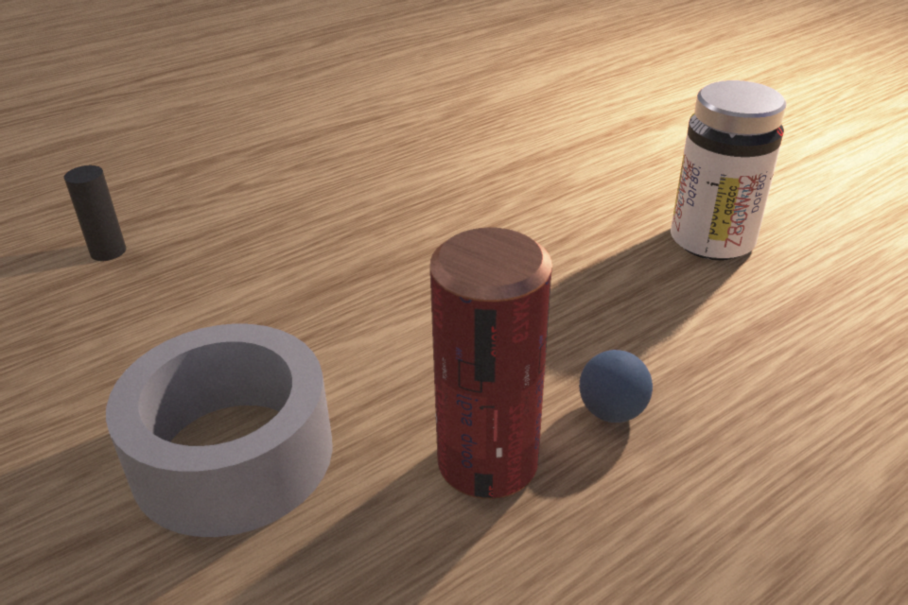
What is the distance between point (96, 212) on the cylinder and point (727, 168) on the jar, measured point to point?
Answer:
426 mm
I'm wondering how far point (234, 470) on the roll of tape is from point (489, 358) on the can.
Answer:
130 mm
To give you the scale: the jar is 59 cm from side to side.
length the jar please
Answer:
119 mm
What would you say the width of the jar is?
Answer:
Roughly 59 mm. The 59 cm figure must have the wrong number or unit.
